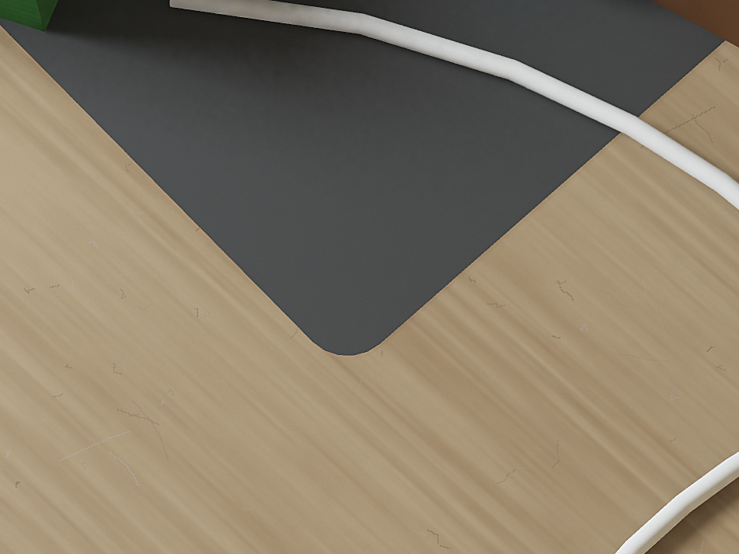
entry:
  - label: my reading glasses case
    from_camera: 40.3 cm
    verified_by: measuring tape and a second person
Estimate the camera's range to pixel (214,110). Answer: 97.8 cm from the camera.
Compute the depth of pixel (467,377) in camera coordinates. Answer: Looks like 94.7 cm.
